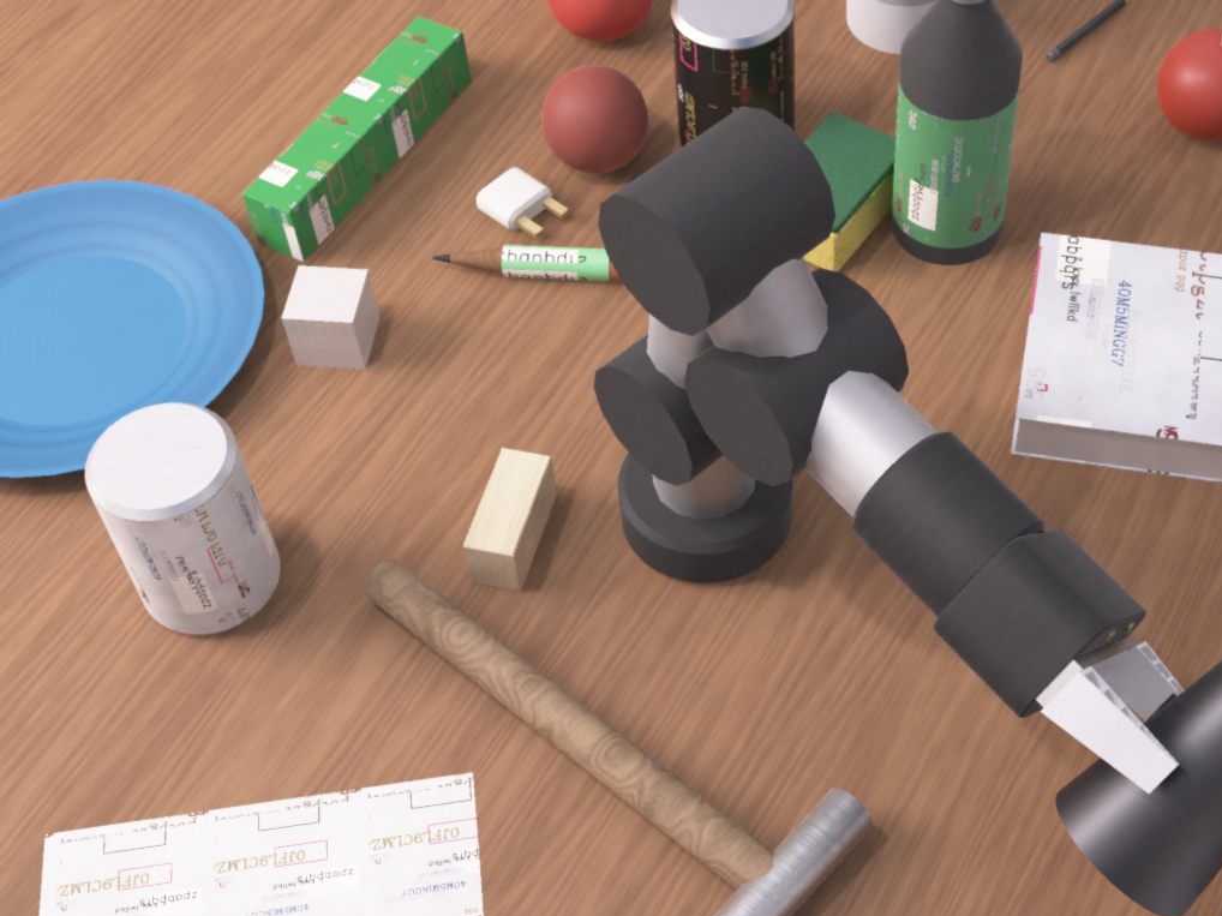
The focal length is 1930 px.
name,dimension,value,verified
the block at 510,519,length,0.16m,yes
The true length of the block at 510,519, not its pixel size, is 0.16m.
